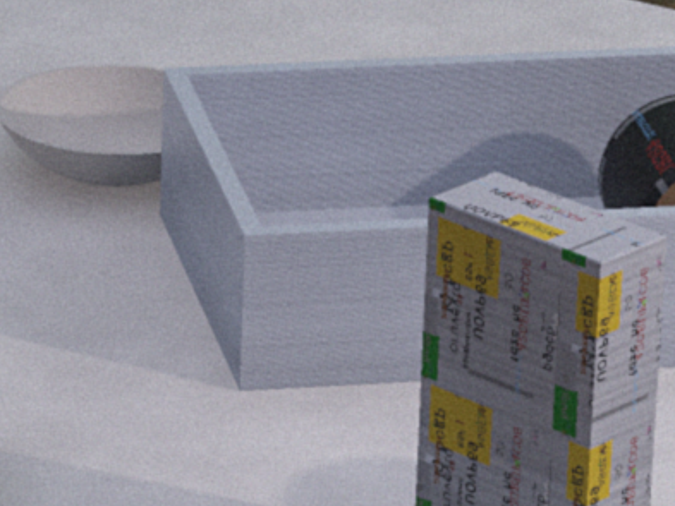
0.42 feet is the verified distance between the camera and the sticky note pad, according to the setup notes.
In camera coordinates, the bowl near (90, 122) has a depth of 9.5 feet.
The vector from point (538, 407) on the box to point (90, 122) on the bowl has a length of 1.8 feet.
